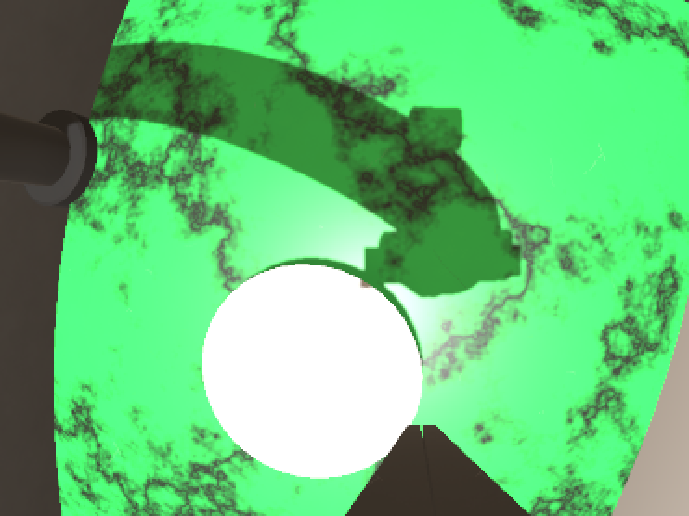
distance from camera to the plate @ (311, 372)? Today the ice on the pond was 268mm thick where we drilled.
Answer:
346mm
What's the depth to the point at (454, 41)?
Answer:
325mm
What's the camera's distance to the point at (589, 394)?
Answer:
324mm
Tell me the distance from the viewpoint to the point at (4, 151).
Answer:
265mm
